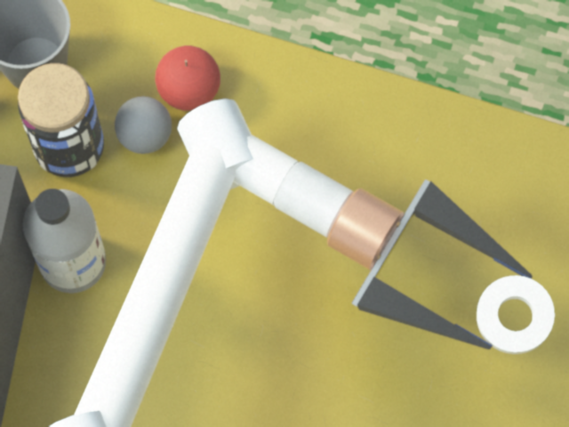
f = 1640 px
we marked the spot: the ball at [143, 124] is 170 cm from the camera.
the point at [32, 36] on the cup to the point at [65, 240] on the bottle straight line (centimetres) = 31
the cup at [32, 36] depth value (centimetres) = 179
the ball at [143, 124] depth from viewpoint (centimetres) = 170
